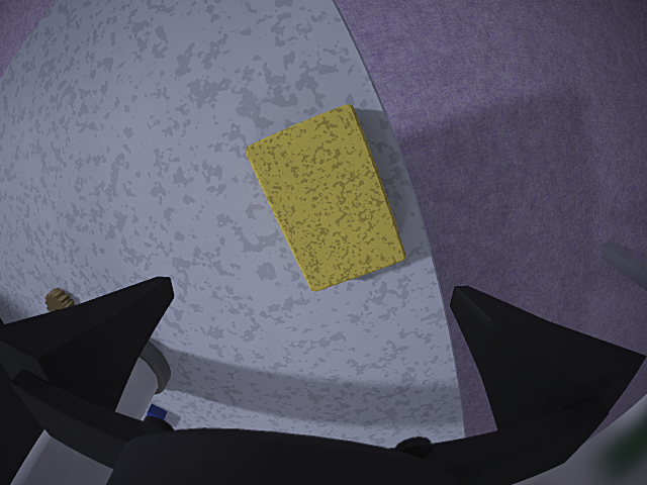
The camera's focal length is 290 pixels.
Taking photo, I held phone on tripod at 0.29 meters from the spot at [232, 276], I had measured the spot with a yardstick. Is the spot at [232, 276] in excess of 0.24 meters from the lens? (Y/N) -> Y
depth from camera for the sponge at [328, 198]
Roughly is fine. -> The camera is 0.22 meters from the sponge at [328, 198].
